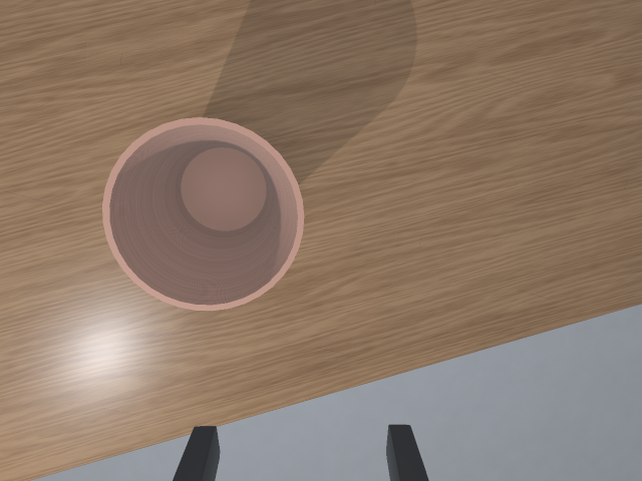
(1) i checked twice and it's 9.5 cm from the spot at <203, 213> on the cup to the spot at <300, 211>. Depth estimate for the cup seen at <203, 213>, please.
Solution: Approximately 24.3 cm.
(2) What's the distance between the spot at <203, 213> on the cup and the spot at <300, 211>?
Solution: 9.5 cm.
